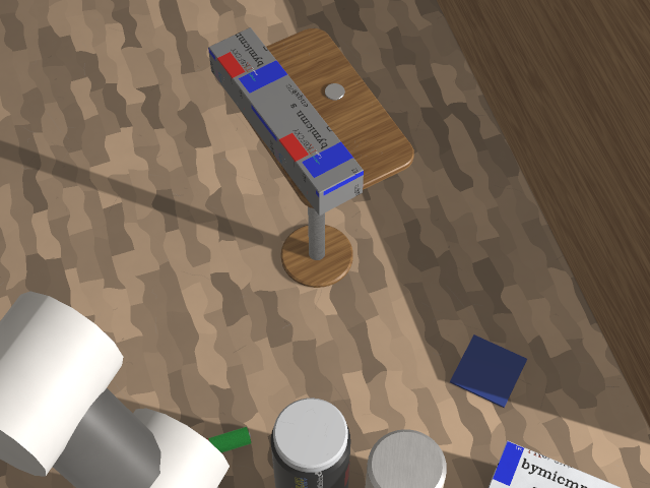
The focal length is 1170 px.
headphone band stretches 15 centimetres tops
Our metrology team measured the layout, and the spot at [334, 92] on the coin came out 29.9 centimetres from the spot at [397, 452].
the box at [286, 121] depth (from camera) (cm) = 90.9
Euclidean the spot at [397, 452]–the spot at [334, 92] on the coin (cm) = 29.9
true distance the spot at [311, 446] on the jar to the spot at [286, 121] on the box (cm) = 25.6
